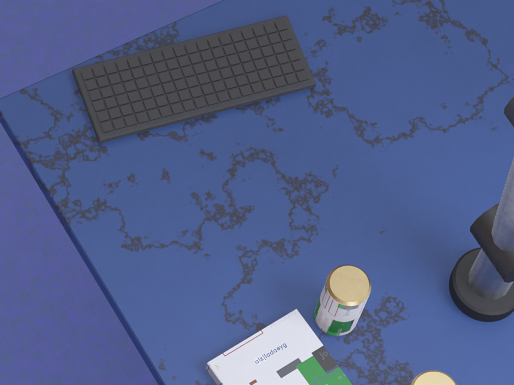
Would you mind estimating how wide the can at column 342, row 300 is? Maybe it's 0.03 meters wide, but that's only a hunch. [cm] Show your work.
Depth ≈ 331.0 cm
Edges: (322, 292), (363, 308)
Apparent size = sqrt((363 - 322)^2 + (308 - 292)^2) = 44 px
Focal length ≈ 2270 px
Physical size = depth * apparent size / focal length = 331.0 * 44 / 2270 = 6.4 cm
